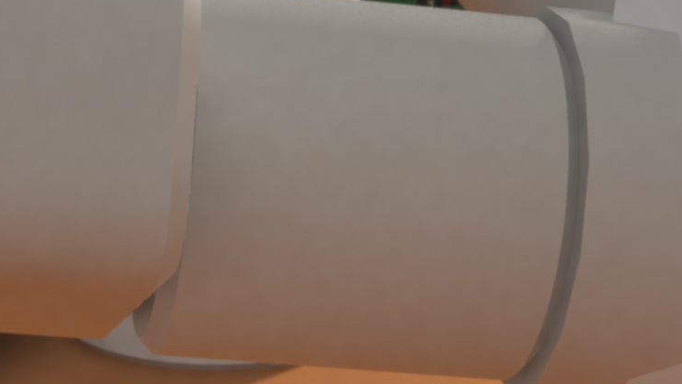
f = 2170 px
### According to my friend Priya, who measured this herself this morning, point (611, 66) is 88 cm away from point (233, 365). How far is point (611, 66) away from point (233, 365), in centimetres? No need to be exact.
88 cm

